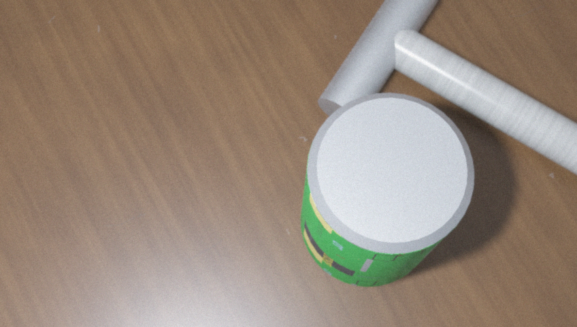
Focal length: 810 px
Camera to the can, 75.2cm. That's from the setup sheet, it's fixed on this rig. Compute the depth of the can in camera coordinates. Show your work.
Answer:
Distance from the camera: about 75.2 cm (your figure)
No estimate is needed, so the answer is 75.2 cm.
